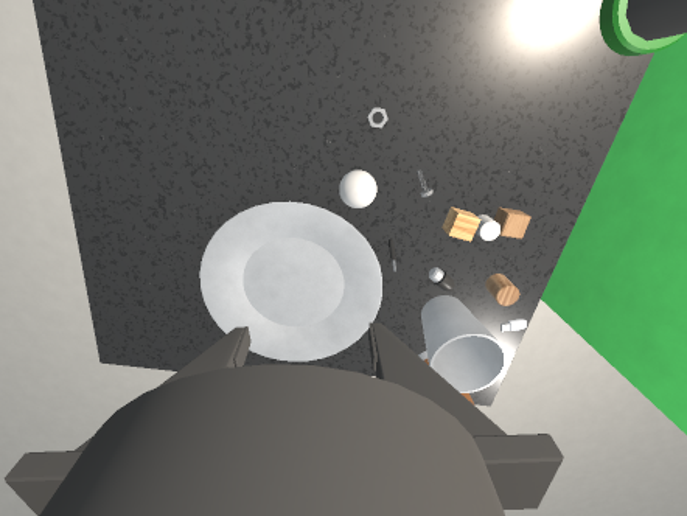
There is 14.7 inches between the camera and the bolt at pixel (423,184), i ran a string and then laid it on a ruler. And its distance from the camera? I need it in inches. 14.7
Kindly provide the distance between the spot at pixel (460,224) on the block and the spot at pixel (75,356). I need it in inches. 75.3
